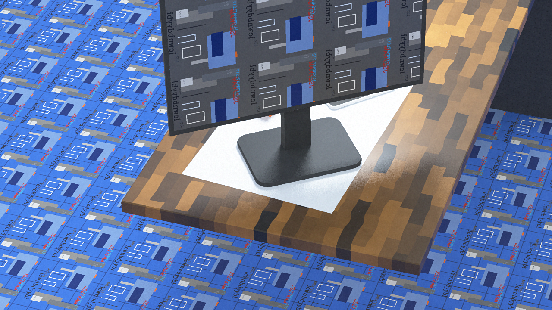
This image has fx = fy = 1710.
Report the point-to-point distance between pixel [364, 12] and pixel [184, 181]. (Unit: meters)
About 0.49 m.
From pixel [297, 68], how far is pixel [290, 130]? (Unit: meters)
About 0.16 m.
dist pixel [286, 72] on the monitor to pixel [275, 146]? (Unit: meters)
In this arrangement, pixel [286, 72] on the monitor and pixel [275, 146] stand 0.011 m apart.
It looks closer to 0.2 m, so I'd double-check that 0.011 m.
